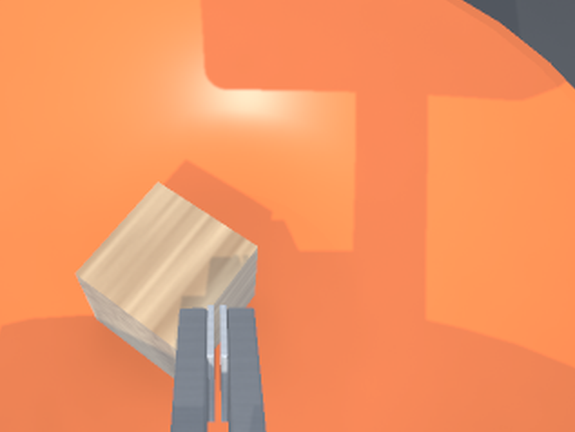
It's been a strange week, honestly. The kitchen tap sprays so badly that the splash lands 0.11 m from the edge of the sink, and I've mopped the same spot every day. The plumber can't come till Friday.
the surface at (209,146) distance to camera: 0.2 m
